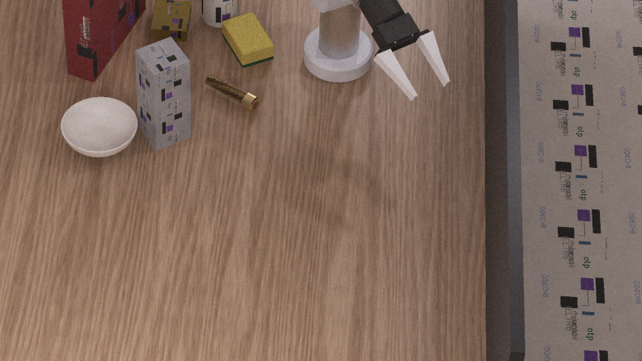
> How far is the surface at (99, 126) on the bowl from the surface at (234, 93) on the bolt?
0.24m
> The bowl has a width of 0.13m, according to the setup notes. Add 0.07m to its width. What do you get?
0.2m
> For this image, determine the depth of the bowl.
3.46m
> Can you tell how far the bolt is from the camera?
3.49m
